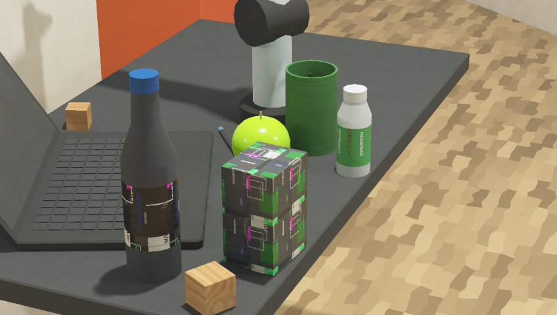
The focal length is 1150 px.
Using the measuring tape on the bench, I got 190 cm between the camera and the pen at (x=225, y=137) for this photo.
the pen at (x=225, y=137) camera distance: 190 cm
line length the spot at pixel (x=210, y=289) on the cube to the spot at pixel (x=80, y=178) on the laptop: 42.5 cm
